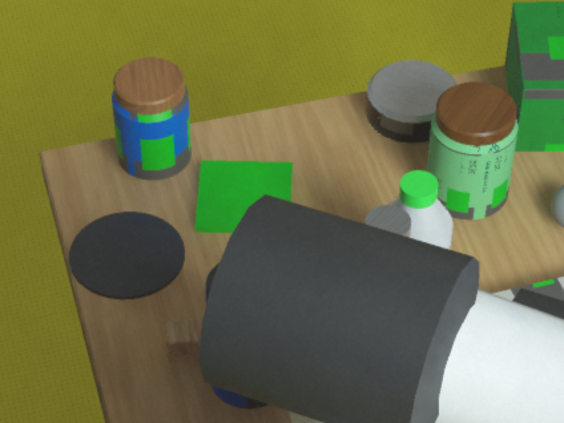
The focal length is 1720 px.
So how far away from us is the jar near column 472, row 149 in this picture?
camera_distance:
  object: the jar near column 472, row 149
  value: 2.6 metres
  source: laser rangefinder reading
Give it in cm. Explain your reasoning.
Depth = 260.0 cm (from the question)
No estimate is needed, so the answer is 260.0 cm.
